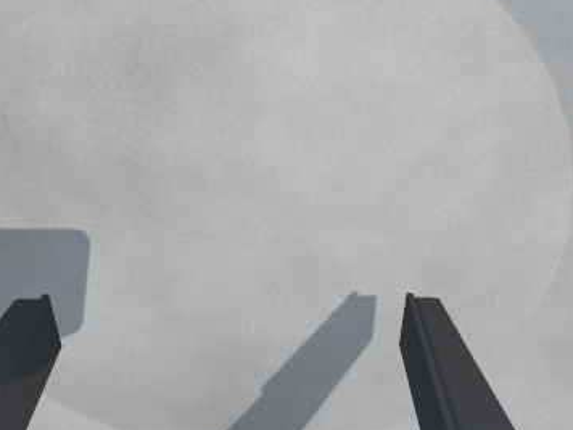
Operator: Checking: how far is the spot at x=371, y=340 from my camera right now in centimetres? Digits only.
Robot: 15.1
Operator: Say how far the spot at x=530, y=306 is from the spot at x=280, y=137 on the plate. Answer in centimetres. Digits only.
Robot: 7.7
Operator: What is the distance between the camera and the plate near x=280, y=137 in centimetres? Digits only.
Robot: 11.8
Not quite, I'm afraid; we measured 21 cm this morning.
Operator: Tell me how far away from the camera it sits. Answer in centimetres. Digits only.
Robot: 21
